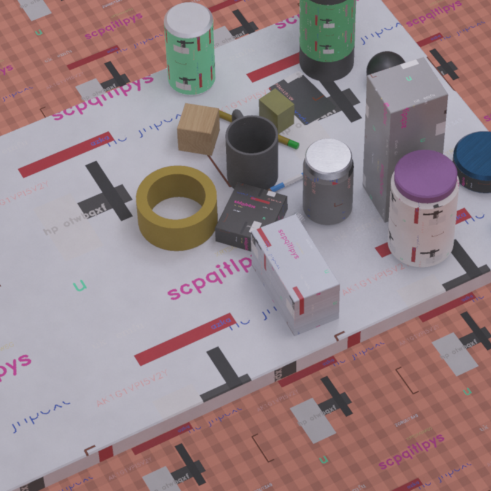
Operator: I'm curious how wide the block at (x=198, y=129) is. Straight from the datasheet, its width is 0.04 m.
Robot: 0.04 m.
